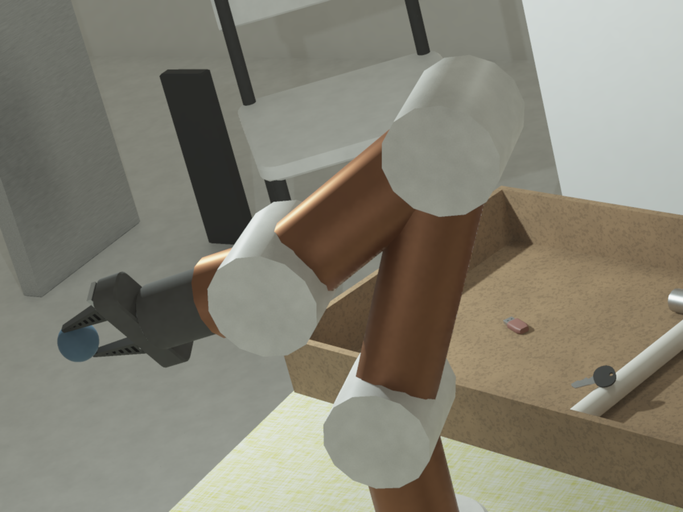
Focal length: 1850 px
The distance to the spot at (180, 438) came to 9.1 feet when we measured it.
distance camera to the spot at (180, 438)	9.1 feet
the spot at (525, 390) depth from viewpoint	5.1 feet
